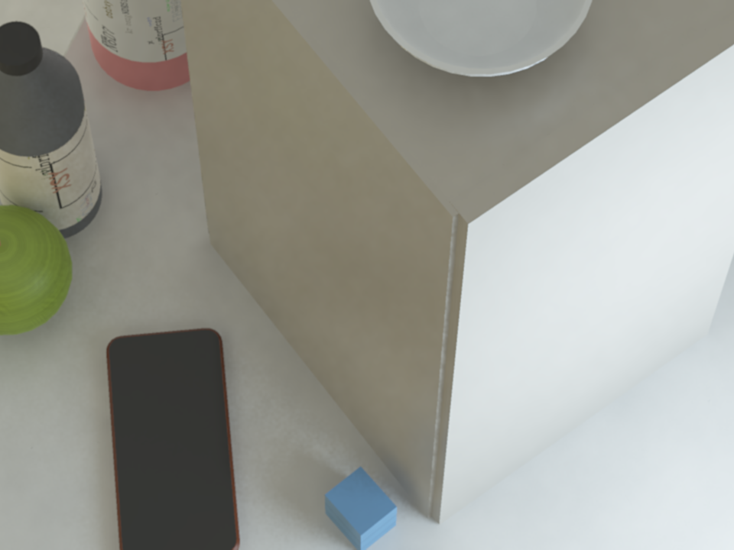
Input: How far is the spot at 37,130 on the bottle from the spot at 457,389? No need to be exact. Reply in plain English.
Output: roughly 1 foot
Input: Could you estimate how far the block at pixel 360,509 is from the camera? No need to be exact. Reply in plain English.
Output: Estimated at 5 feet.
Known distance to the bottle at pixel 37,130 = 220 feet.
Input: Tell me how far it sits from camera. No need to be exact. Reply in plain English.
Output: About 5 feet, going by the photo. Is 220 feet a typo?
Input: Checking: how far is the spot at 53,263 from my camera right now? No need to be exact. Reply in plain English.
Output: 5 feet.
